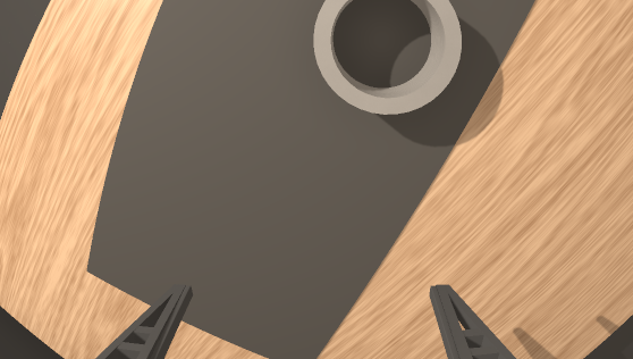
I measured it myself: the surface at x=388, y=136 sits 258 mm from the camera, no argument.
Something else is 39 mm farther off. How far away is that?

297 mm

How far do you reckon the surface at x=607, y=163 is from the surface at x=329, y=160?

203 mm

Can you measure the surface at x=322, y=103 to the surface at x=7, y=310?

395 mm

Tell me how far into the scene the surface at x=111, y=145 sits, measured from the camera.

275 mm

